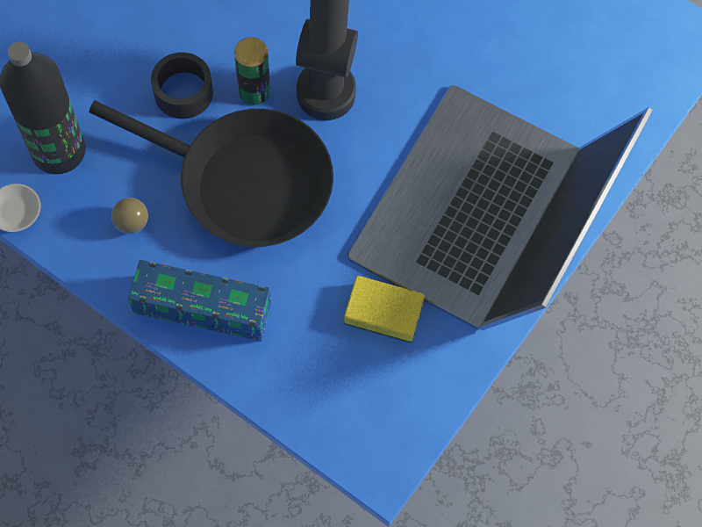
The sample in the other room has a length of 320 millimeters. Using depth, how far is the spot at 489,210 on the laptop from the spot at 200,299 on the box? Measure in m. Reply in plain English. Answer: They're about 0.48 metres apart.
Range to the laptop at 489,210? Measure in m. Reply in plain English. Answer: Its depth is about 2.12 metres.
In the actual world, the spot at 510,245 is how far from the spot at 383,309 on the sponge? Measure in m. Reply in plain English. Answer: I'd say 0.23 metres.
